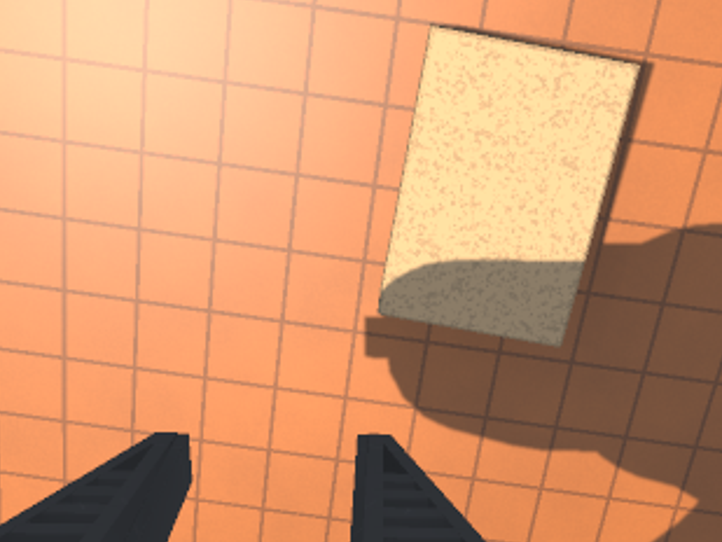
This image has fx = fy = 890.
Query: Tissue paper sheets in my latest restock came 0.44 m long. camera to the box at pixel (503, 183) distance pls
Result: about 0.192 m
